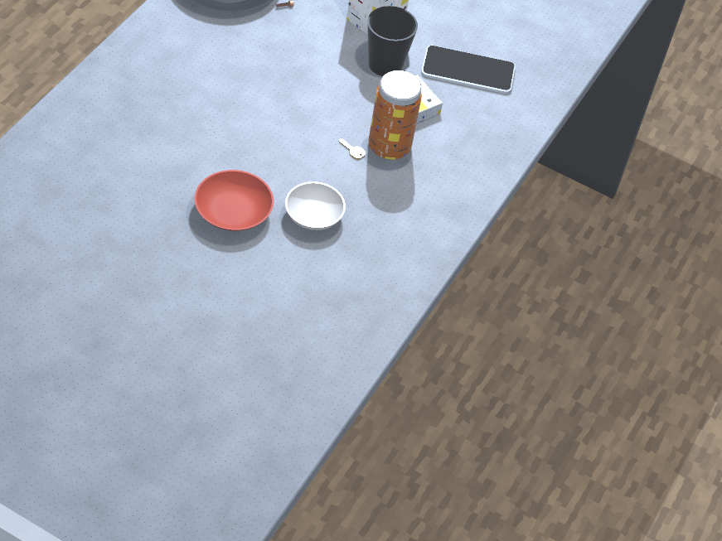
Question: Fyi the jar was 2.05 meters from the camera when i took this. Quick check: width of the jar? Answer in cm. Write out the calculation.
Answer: Distance from the camera ≈ 205.0 cm, as given
Edge pixels: (373, 110), (416, 119)
Span in the image = √((416 − 373)² + (119 − 110)²) = 44 px
Focal length ≈ 1570 px
Actual span = distance from the camera × span in the image / focal length = 205.0 × 44 / 1570 = 5.7 cm
